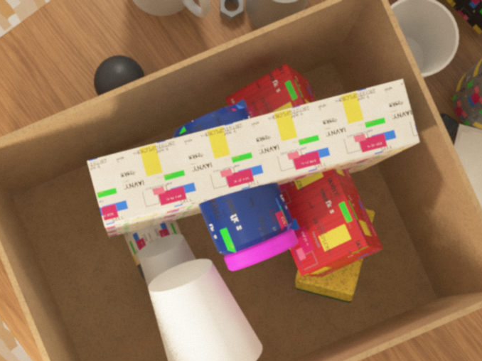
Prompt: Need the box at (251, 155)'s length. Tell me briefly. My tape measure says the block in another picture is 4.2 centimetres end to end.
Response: 27.9 centimetres or so.

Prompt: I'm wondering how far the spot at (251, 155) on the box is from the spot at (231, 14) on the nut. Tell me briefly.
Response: Around 30.4 centimetres.

